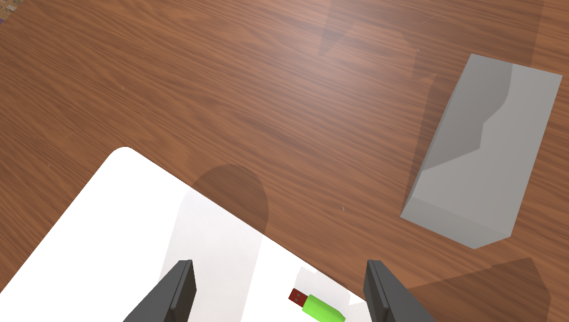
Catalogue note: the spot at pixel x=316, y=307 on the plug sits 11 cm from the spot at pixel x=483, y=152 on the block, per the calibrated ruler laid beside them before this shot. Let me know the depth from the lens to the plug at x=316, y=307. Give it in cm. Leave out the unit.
16.6

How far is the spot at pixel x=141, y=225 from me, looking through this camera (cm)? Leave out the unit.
21.6

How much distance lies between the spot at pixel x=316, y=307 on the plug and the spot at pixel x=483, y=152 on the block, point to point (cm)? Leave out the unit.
11

